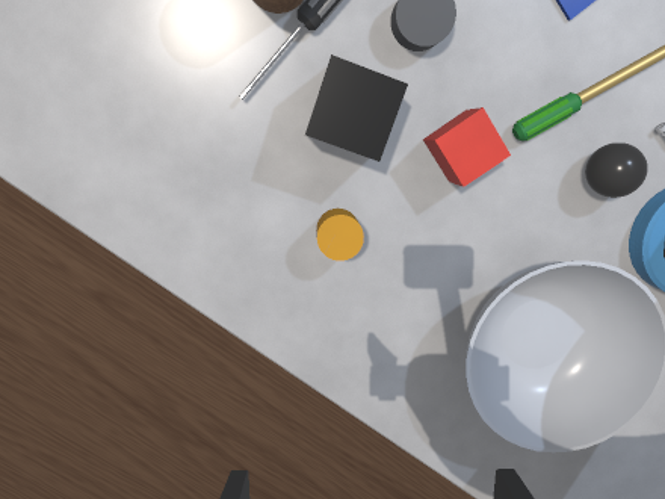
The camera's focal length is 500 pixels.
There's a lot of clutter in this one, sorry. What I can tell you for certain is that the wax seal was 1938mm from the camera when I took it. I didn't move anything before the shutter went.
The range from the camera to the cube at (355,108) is 316mm.
